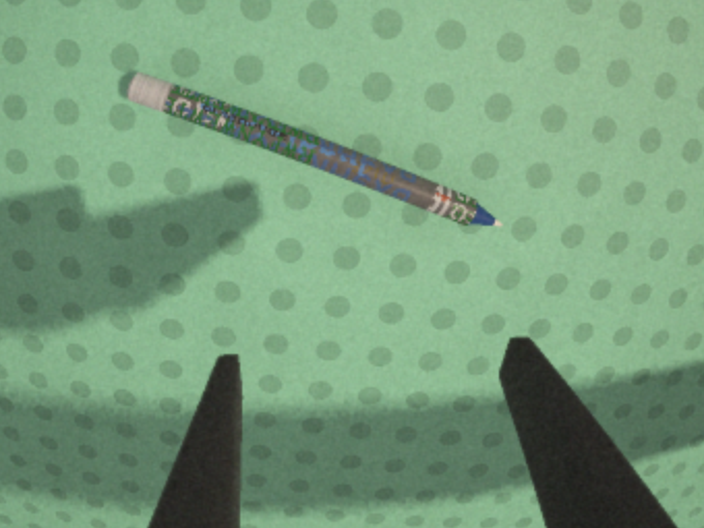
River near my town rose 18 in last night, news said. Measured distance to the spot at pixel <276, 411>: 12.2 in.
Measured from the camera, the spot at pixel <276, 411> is 12.2 in away.
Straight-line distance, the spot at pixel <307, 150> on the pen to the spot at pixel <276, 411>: 5.9 in.
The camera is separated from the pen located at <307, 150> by 9.1 in.
